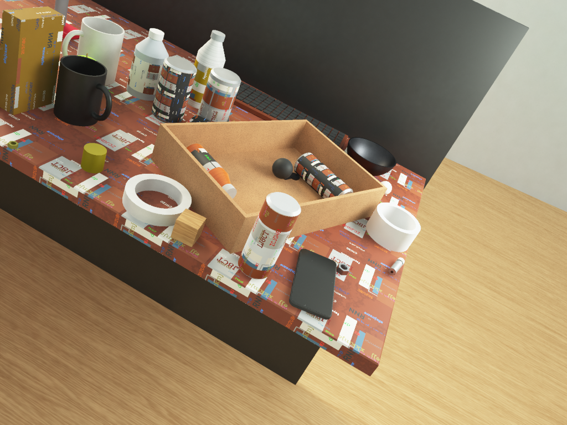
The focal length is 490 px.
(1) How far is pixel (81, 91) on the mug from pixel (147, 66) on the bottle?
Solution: 20.3 cm.
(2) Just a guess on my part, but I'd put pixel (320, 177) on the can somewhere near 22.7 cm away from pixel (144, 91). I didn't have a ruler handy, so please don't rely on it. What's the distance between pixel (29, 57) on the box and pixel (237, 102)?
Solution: 50.8 cm.
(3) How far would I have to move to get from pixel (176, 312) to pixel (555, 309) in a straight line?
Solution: 235.2 cm.
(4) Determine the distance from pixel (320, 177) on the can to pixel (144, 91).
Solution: 42.1 cm.
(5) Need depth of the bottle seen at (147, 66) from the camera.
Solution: 102.2 cm.
